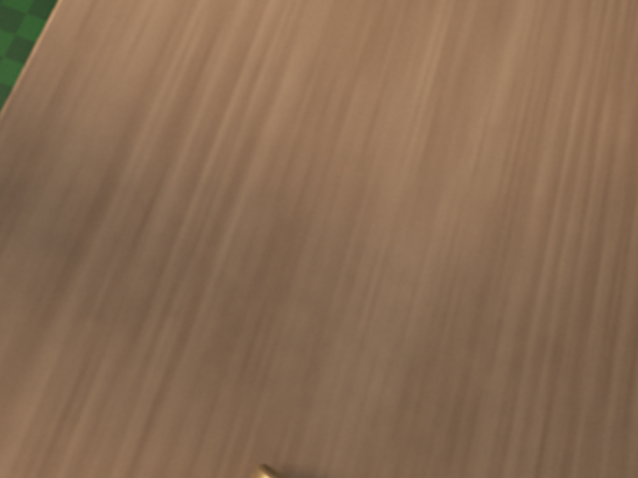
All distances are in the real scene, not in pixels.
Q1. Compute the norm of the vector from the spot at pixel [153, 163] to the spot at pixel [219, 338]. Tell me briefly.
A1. Approximately 5.9cm.

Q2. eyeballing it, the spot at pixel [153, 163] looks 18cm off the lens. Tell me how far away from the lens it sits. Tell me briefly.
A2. The depth is 16.4cm.

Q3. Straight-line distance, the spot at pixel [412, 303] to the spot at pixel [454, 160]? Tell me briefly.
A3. About 5.4cm apart.

